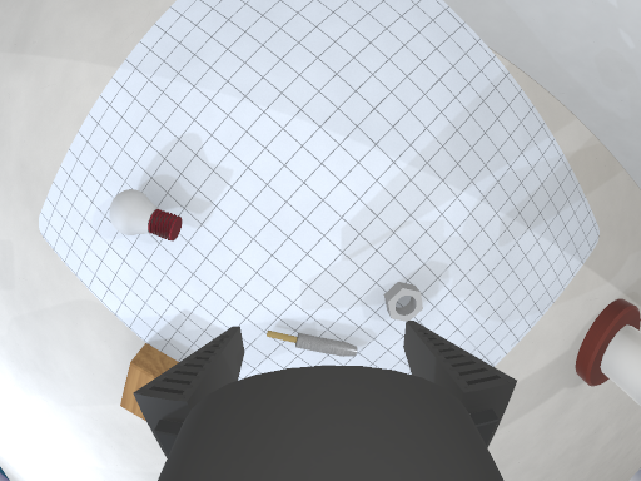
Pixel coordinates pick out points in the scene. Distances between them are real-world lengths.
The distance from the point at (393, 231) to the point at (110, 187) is 6.6 inches.
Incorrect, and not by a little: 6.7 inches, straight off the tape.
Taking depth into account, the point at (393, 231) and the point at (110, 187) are 6.7 inches apart.
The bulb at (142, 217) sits 5.4 inches from the camera.
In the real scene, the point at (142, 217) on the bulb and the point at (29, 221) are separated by 5 inches, point to point.
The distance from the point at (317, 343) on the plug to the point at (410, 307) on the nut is 2.3 inches.
